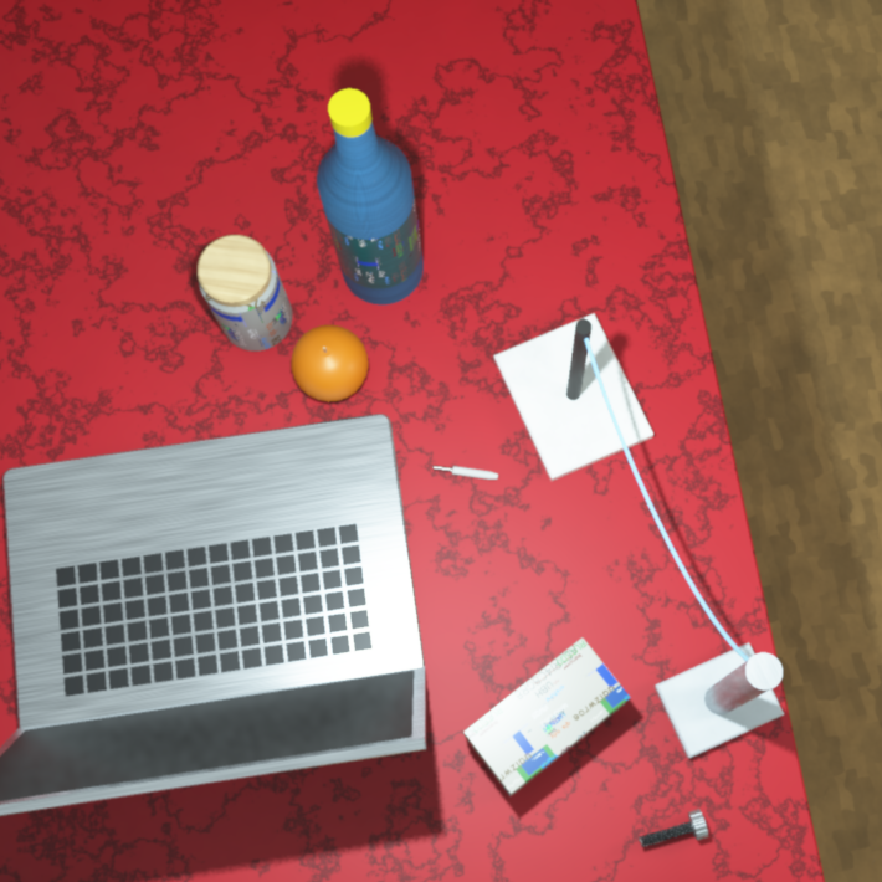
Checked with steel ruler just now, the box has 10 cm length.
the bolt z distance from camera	96 cm
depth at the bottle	91 cm
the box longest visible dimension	10 cm
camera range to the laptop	100 cm
